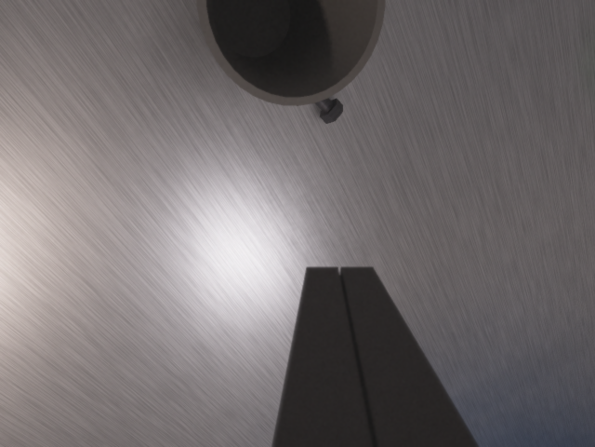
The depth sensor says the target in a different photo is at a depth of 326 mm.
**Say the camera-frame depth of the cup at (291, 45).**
205 mm

